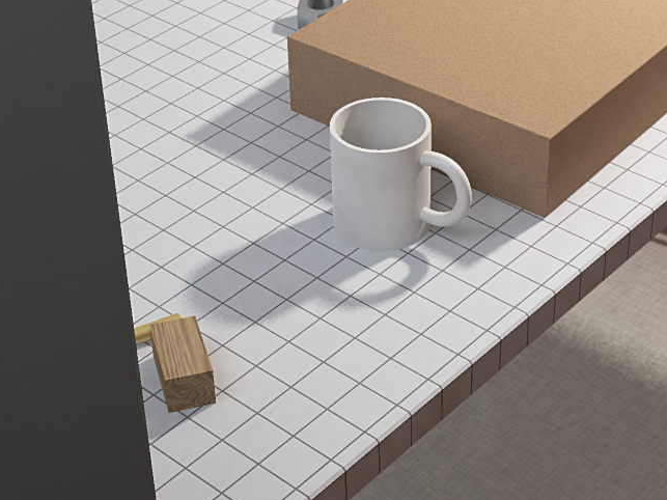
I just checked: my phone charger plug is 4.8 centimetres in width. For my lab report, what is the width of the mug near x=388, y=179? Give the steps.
Depth ≈ 104.8 cm
Endpoints: (332, 176), (463, 171)
Apparent span = √((463 − 332)² + (176 − 171)²) = 131 px
Focal length ≈ 1540 px
True span = depth × apparent span ÷ focal length = 104.8 × 131 ÷ 1540 = 8.9 cm
